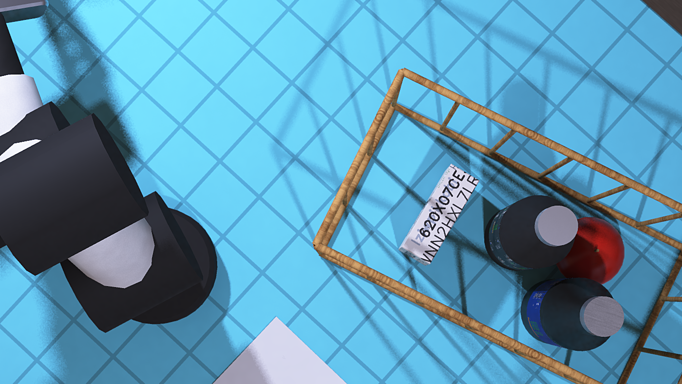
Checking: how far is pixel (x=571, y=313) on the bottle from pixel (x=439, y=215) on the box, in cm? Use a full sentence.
Pixel (x=571, y=313) on the bottle and pixel (x=439, y=215) on the box are 16.8 cm apart.
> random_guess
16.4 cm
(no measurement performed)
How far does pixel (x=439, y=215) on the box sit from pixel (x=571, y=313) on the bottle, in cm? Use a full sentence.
Pixel (x=571, y=313) on the bottle and pixel (x=439, y=215) on the box are 16.8 cm apart.
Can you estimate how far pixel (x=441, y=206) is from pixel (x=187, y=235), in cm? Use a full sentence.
As the crow flies, pixel (x=187, y=235) to pixel (x=441, y=206) is 23.1 cm.
